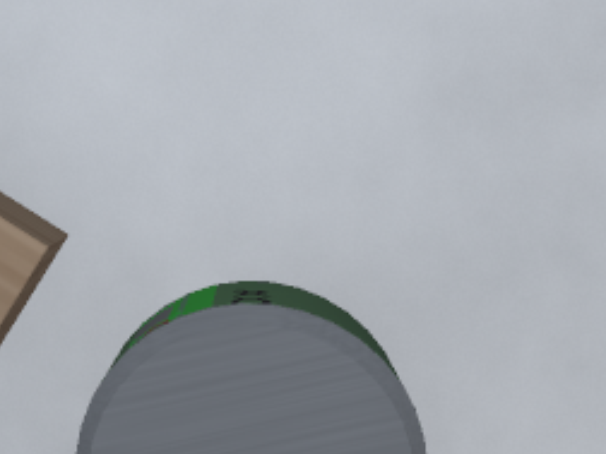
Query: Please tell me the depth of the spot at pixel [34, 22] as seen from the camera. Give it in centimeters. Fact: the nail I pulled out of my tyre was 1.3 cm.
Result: About 20.1 cm.
